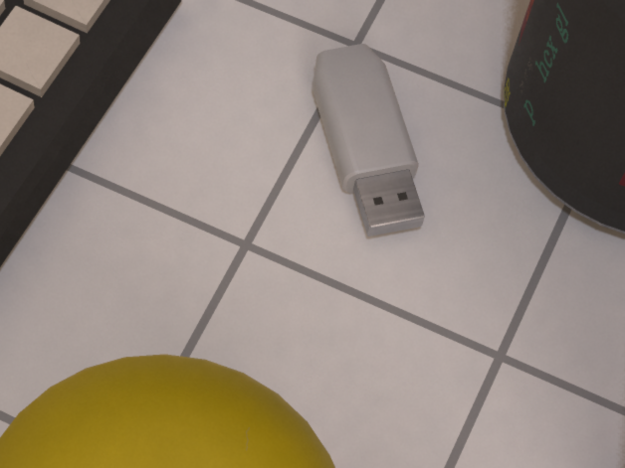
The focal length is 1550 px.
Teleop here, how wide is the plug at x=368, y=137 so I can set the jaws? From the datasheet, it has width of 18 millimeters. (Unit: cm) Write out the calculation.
Real size ≈ 1.8 cm, as given
There's nothing to calculate: the width is 1.8 cm.
